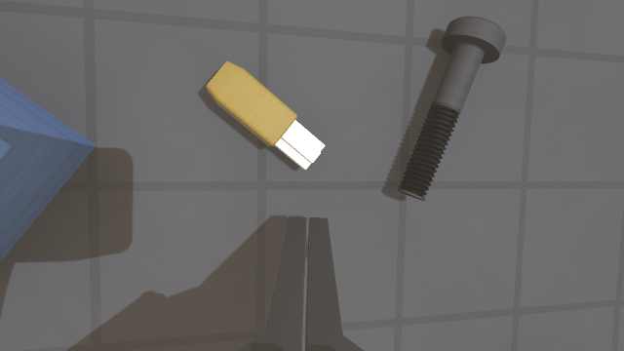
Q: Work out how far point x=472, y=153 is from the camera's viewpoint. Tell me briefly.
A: The depth is 168 millimeters.
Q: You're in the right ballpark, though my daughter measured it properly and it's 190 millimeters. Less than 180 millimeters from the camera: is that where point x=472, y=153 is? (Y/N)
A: N
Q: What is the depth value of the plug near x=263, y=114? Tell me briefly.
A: That's 150 millimeters.
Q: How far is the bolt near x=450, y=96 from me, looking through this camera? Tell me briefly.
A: That's 164 millimeters.
